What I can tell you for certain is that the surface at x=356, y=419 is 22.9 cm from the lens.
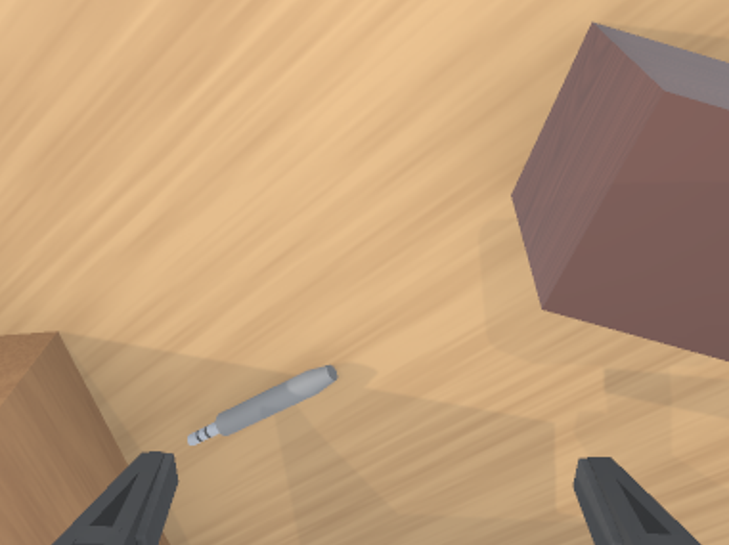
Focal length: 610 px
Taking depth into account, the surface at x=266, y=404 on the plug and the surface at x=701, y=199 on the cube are 15.4 cm apart.
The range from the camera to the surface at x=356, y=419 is 22.9 cm.
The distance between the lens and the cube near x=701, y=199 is 11.2 cm.
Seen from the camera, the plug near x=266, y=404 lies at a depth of 21.7 cm.
